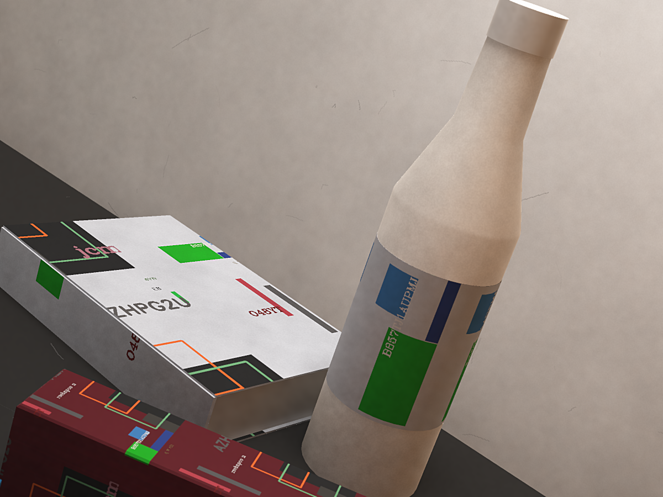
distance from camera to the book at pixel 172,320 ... 0.517 meters
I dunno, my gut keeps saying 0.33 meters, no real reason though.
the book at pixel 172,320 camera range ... 0.517 meters
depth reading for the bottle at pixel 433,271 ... 0.444 meters
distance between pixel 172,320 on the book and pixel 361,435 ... 0.113 meters
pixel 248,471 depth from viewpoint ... 0.386 meters
